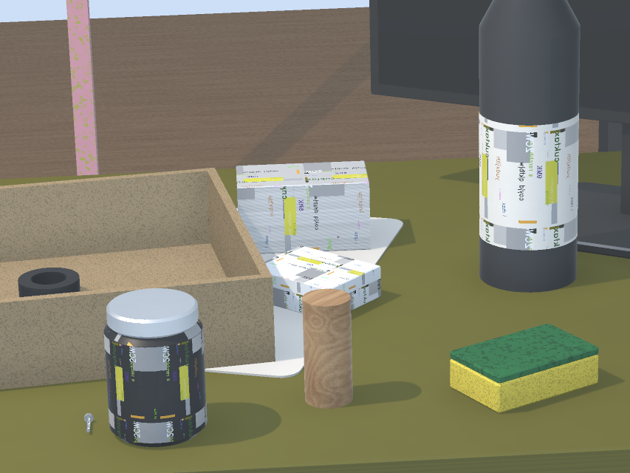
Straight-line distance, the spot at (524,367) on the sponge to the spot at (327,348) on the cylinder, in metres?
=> 0.15 m
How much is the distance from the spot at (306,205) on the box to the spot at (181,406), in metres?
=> 0.43 m
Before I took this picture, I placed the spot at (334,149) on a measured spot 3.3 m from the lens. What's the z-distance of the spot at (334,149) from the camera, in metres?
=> 3.3 m
